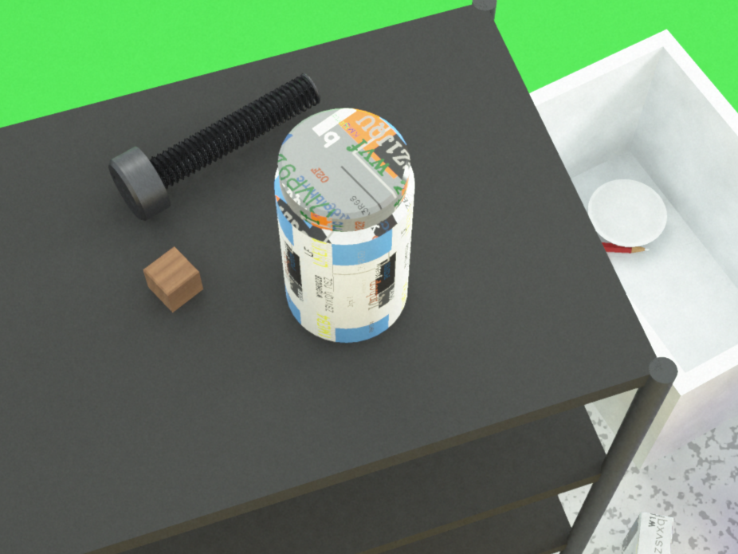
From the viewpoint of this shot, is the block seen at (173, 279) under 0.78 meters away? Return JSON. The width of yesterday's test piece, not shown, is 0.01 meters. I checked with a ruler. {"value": true}
